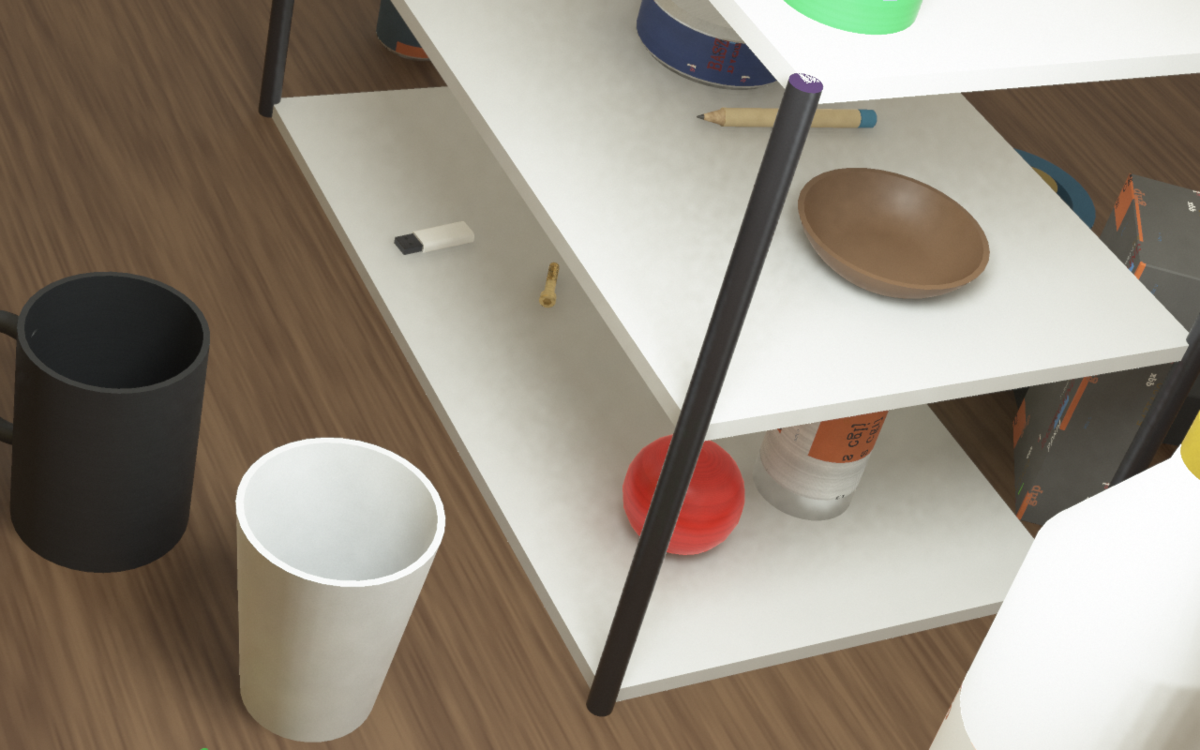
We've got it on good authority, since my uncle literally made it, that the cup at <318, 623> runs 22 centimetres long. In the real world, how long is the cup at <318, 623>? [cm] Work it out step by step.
Physical span = 22.0 cm (your figure)
Answer: 22.0 cm
